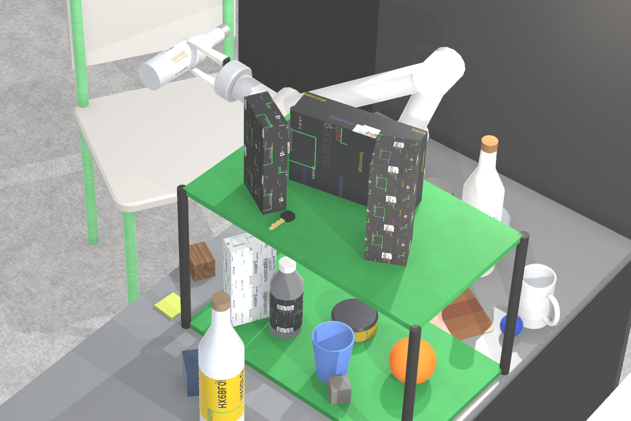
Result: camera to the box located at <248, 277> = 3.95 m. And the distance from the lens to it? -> 3.95 m.
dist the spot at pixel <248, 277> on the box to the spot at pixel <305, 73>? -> 1.85 m.
